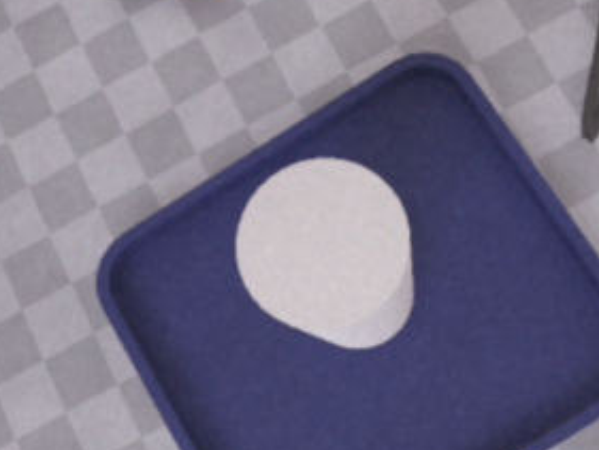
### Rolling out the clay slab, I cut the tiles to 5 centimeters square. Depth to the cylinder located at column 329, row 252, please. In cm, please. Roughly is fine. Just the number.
13

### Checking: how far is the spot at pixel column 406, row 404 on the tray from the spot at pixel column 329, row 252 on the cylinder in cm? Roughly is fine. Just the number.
9

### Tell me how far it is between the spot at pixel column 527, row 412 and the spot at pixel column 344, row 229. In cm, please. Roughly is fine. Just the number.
11

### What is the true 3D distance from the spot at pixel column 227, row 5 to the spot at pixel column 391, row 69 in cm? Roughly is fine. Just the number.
9

